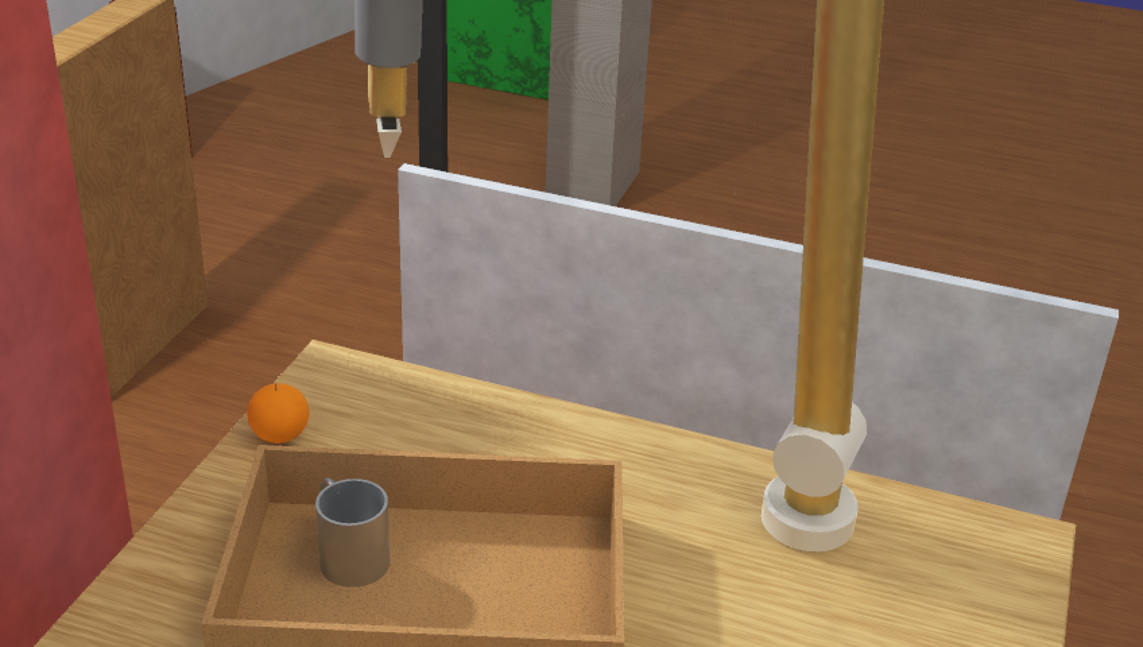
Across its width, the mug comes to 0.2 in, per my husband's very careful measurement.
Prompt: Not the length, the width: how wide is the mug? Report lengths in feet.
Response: I think there's been a mix-up: it looks like 0.2 feet, not 0.2 in.

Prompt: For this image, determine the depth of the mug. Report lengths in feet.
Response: 4.7 feet

